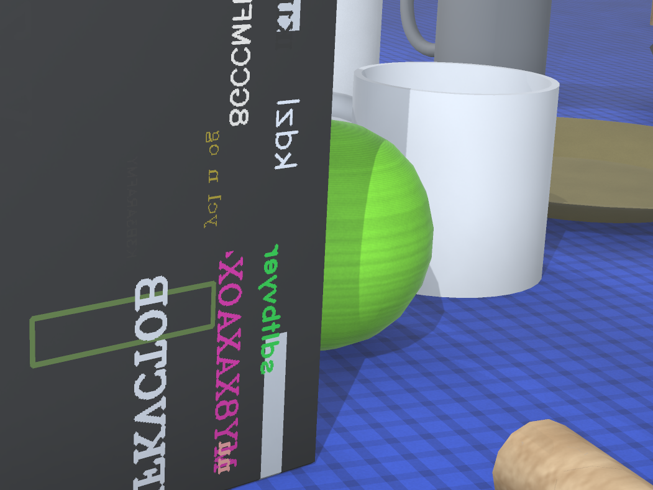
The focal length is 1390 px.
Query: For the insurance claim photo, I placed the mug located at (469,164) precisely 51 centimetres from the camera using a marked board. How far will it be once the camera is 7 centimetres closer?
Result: 44 centimetres
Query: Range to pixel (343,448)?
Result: 38.7 centimetres
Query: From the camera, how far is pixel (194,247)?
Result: 33.1 centimetres
